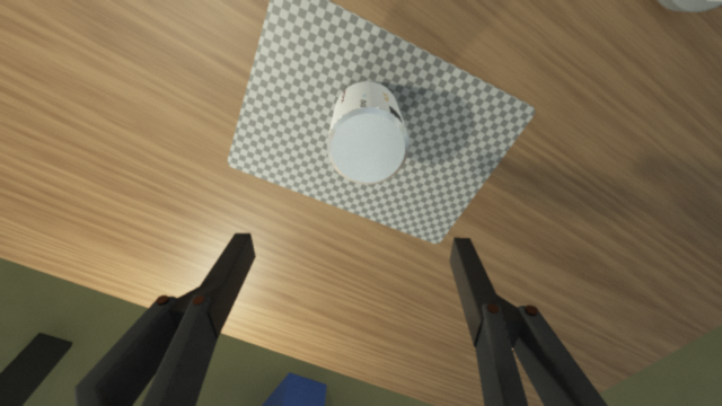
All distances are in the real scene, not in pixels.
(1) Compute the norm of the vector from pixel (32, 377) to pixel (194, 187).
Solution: 1811 millimetres
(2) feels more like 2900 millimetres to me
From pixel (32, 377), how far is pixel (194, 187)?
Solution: 1811 millimetres
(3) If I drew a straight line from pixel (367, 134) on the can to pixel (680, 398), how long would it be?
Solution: 2743 millimetres
